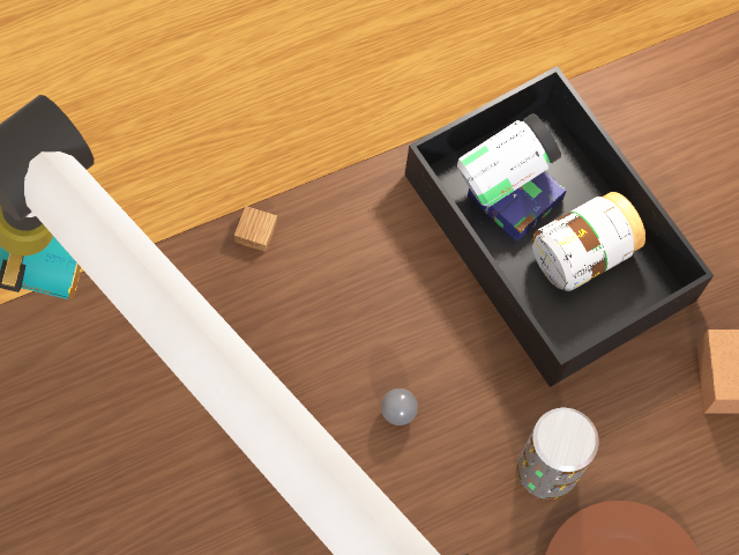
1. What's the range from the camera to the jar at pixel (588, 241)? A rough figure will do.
~162cm
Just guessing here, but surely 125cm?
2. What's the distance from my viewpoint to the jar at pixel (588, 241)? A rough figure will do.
~162cm
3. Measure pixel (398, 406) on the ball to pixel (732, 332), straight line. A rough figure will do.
~37cm
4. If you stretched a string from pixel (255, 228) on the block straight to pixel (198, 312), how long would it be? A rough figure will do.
~55cm
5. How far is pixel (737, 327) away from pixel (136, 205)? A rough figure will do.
~114cm
